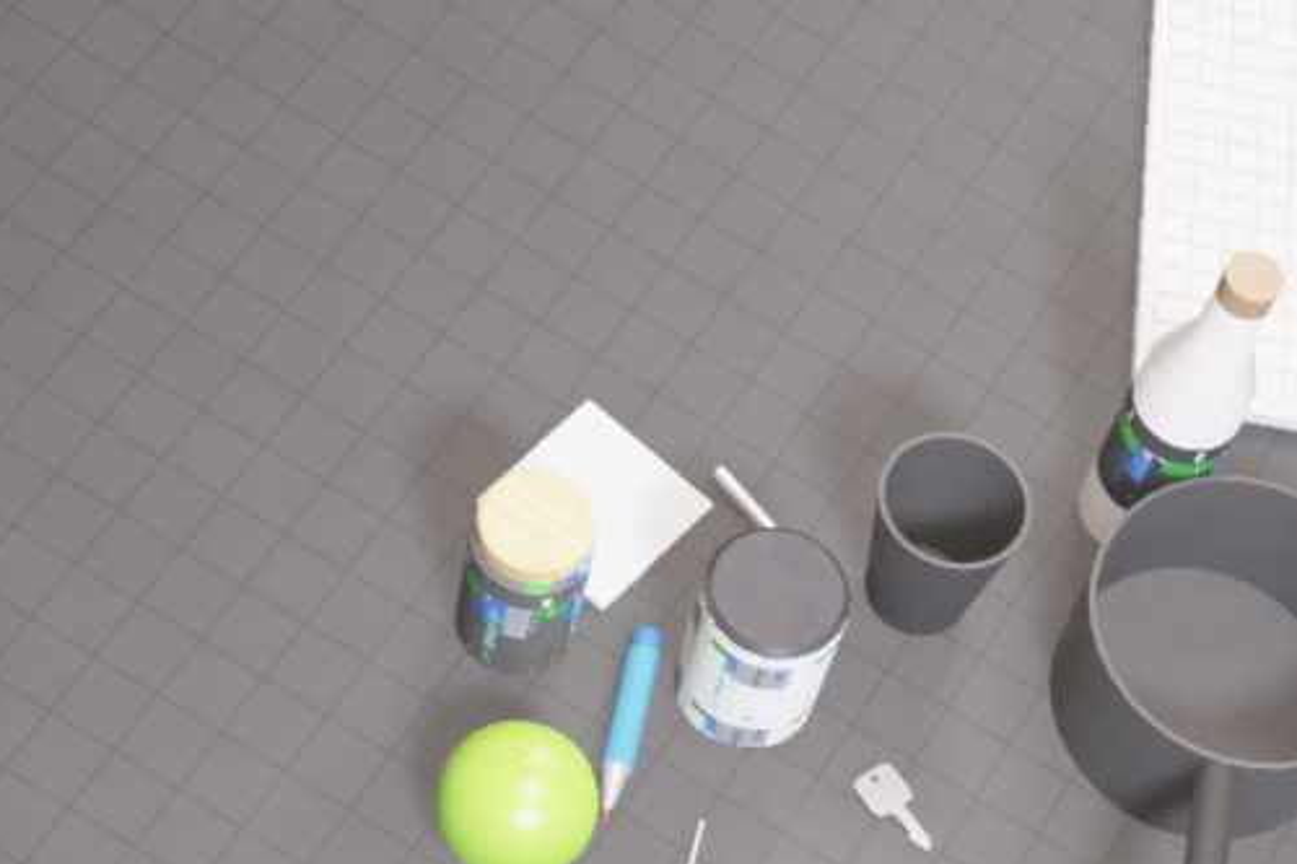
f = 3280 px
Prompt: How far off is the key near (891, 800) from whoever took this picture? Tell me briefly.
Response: I'd say 1.7 metres.

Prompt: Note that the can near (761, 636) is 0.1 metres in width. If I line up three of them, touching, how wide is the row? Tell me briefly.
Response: Going by the figure you gave, it's 0.3 metres.

